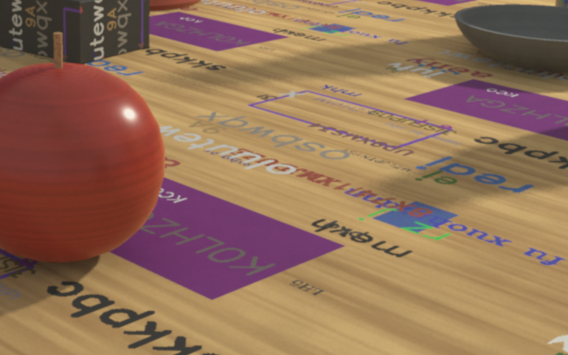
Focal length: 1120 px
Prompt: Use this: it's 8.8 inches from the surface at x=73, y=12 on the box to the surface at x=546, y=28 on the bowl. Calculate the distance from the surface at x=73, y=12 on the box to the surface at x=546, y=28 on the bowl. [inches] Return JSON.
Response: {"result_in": 8.8}

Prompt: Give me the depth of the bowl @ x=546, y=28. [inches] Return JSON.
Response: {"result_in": 21.1}

